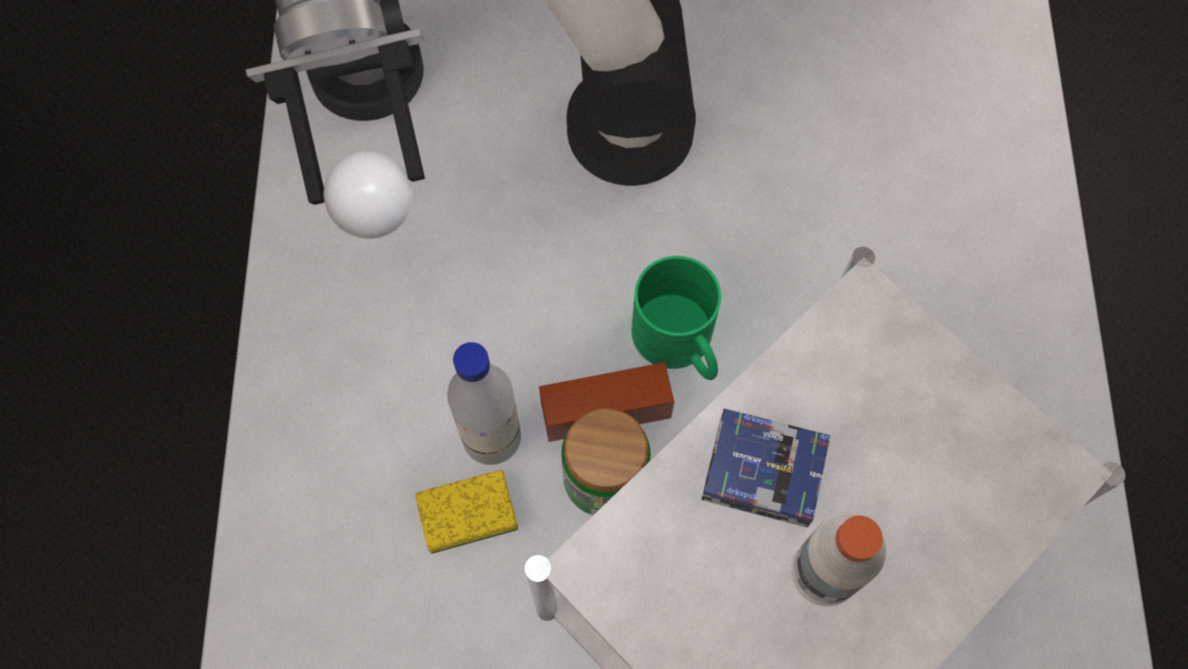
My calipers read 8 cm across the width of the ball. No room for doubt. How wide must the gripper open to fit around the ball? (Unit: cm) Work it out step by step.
Physical size = 8.0 cm (given)
So the width is 8.0 cm.
